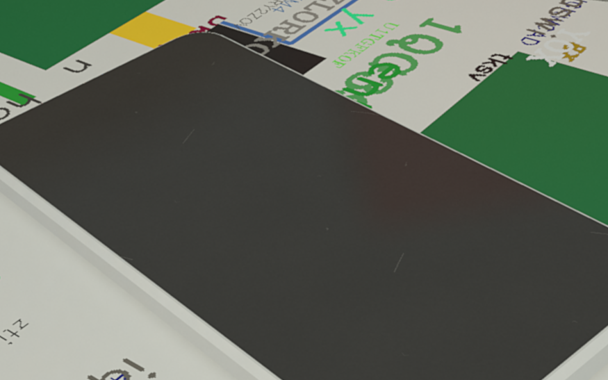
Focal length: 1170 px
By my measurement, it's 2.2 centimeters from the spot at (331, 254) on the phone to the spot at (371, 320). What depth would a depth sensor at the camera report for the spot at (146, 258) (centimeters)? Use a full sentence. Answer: Relative to the camera, the spot at (146, 258) sits at a depth of 24.4 centimeters.
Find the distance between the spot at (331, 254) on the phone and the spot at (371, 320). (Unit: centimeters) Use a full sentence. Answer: Measured point to point, the spot at (331, 254) on the phone and the spot at (371, 320) are 2.2 centimeters apart.
